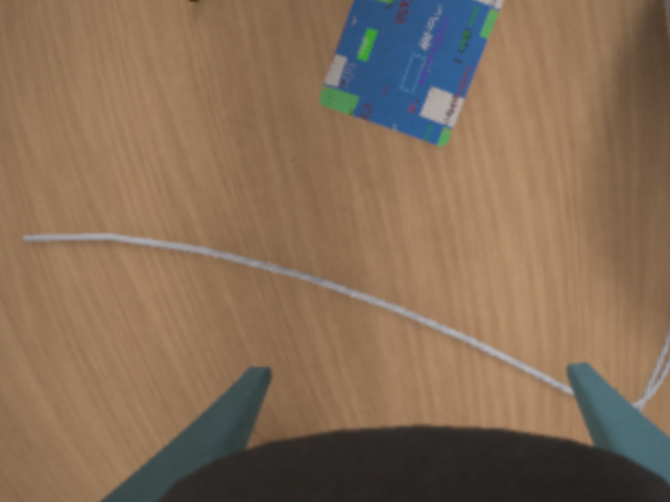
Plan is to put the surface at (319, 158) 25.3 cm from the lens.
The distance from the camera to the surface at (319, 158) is 19.8 cm.
